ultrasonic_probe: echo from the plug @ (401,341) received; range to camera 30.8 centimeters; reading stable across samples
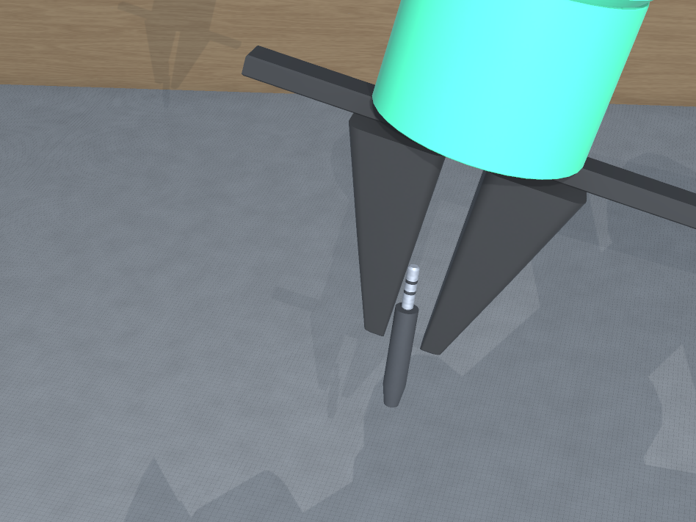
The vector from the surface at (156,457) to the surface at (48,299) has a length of 51.5 centimeters.
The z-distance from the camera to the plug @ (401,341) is 30.8 centimeters.
